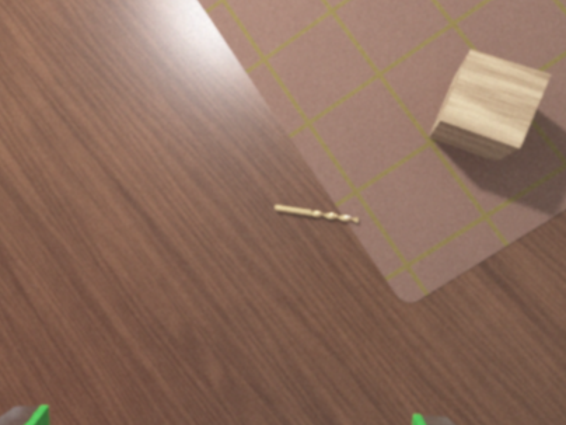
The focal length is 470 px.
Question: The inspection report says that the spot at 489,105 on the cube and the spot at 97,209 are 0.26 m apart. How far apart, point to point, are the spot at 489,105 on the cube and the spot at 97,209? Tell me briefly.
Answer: 0.26 m, going by the figure you gave.

